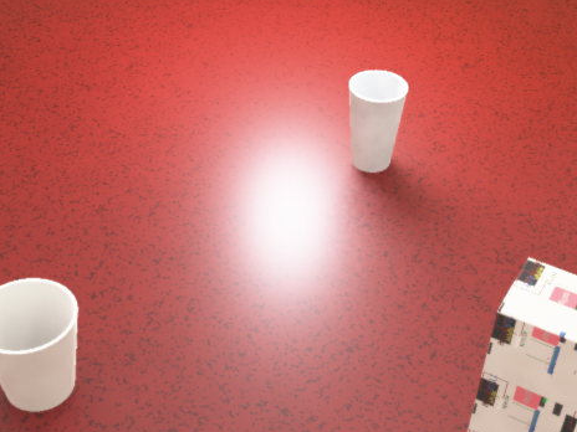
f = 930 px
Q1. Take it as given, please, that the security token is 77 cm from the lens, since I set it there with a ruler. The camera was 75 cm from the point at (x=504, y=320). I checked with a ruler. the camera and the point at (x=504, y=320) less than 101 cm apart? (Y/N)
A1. Y

